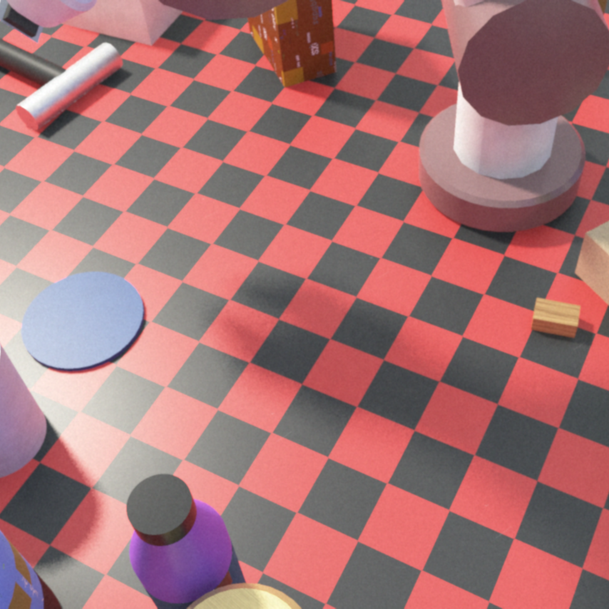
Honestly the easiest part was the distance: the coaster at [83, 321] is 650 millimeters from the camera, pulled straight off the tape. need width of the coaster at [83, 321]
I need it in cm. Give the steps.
Depth ~ 65.0 cm (given)
Opposite edges: (27, 349), (138, 293)
Apparent span = sqrt((138 - 27)**2 + (349 - 293)**2) = 124 px
Focal length ~ 860 px
True span = depth * apparent span / focal length = 65.0 * 124 / 860 = 9.4 cm
